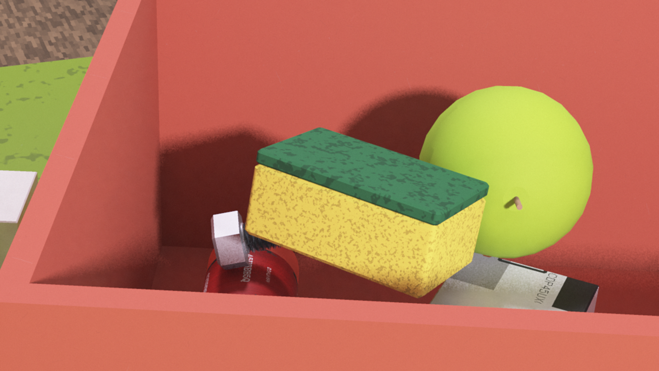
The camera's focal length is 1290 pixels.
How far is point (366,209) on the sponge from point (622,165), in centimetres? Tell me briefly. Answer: Straight line: 22.4 centimetres.
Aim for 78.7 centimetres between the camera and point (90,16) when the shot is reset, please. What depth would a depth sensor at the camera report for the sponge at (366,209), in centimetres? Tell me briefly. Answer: It's roughly 52.2 centimetres from the lens.
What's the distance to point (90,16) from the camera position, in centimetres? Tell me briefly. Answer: I'd say 276.9 centimetres.
